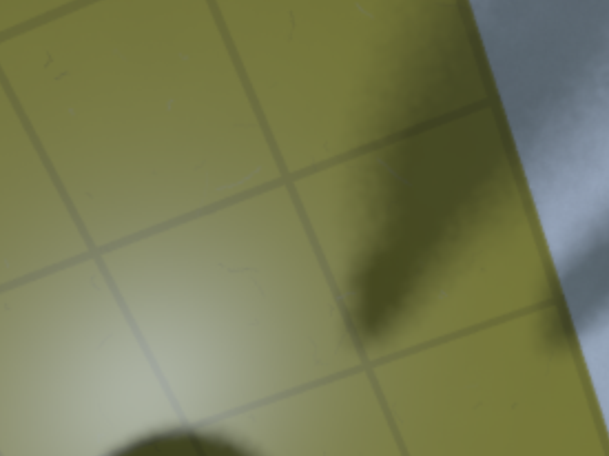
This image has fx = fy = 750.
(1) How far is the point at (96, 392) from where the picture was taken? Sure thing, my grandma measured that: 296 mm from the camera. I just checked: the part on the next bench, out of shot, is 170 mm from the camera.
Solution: 296 mm
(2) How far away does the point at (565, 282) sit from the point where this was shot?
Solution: 262 mm
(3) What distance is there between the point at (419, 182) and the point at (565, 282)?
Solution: 65 mm
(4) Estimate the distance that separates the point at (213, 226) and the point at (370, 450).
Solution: 105 mm
